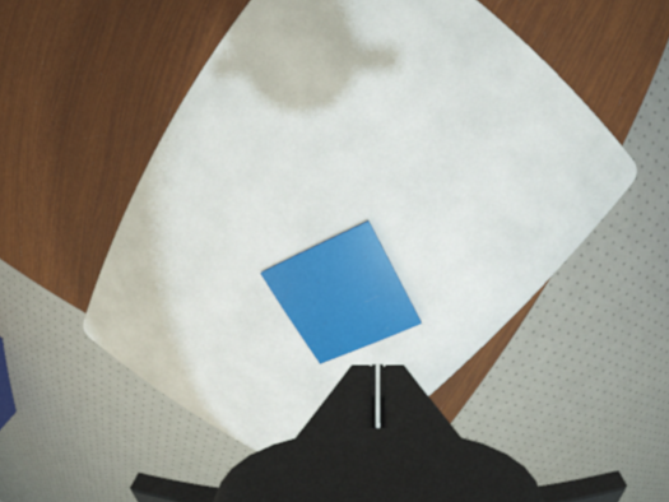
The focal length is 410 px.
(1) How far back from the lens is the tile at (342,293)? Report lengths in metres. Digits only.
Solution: 0.348
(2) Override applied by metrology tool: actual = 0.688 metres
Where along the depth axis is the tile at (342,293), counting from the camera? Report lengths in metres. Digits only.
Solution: 0.688
